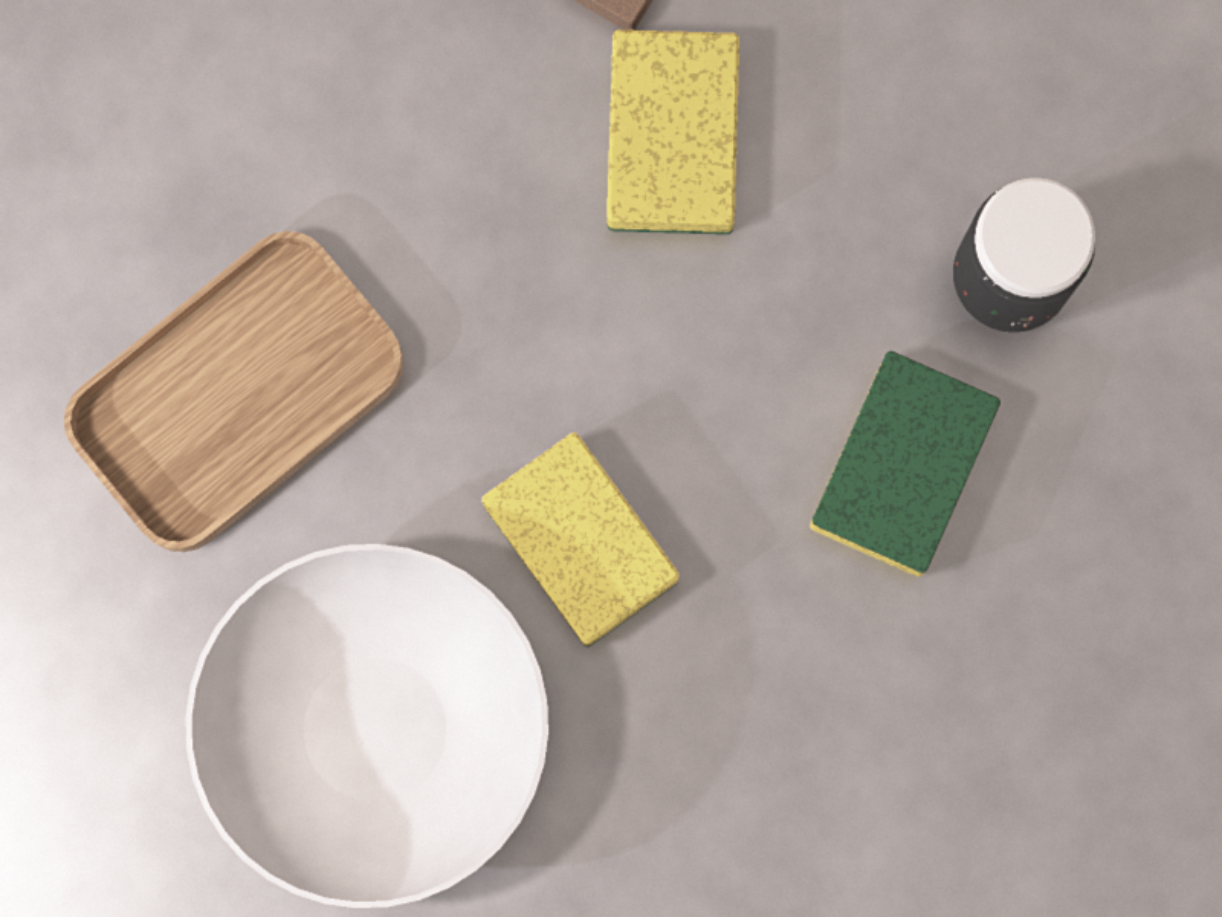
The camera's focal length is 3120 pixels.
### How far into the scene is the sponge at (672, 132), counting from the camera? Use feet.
I'd estimate 5.5 feet.

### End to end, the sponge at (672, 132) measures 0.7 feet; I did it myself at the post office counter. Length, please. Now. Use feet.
0.7 feet.

